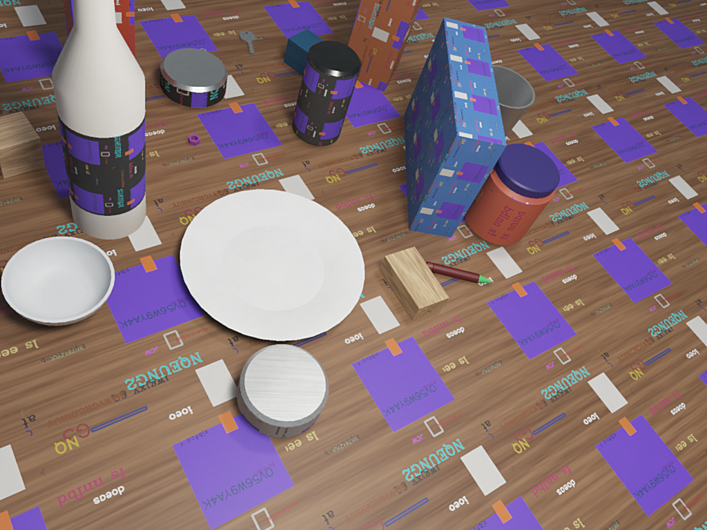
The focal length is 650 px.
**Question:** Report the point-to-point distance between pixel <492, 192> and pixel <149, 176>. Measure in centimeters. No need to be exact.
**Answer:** 41cm

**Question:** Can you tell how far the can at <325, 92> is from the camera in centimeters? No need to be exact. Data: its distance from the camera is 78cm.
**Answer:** 78cm from the camera.

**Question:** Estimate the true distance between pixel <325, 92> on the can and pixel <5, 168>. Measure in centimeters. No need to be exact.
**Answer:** I get 37cm.

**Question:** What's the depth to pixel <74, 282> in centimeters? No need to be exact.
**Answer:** 65cm from the camera.

